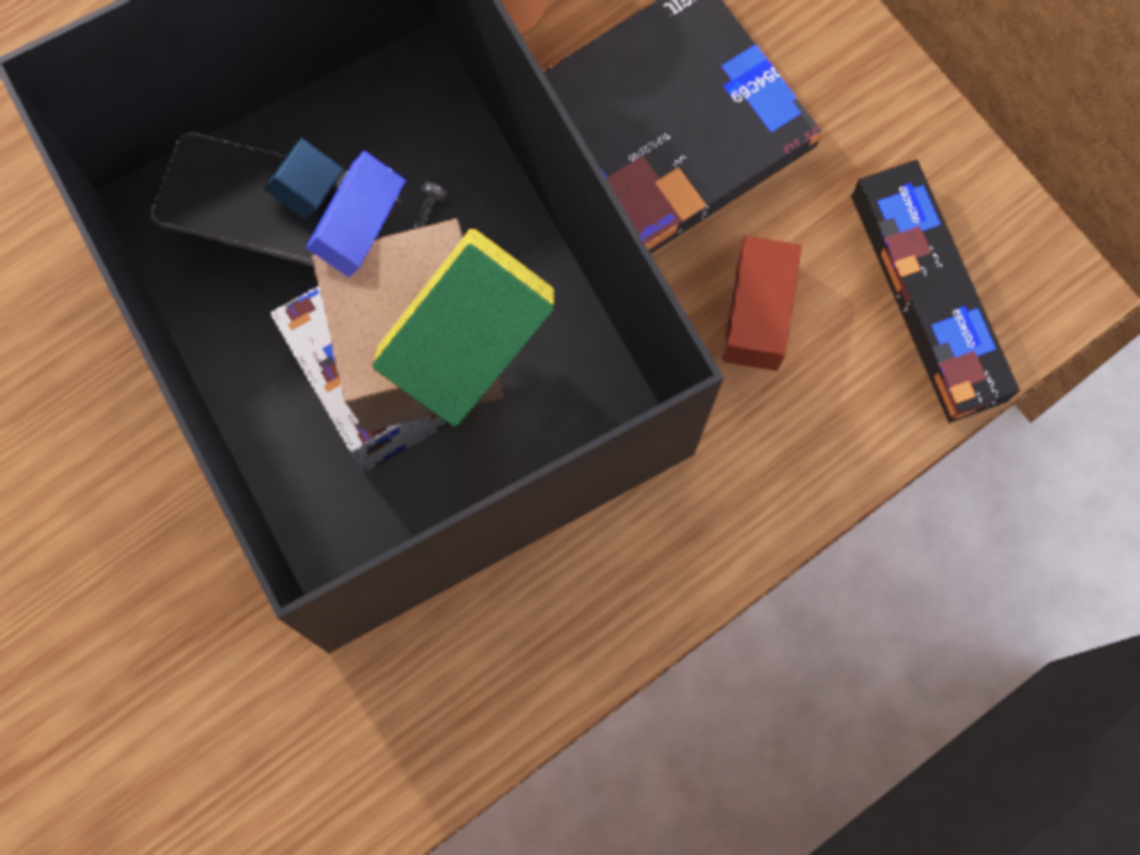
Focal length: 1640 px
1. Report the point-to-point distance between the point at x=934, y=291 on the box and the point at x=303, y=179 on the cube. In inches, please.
18
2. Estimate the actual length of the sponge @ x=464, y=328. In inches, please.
4.1
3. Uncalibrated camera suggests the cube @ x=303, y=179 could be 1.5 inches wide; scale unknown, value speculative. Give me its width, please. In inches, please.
1.4
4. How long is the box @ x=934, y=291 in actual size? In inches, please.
7.6
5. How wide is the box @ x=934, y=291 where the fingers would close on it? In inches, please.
2.1
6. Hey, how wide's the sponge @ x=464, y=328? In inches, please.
2.7
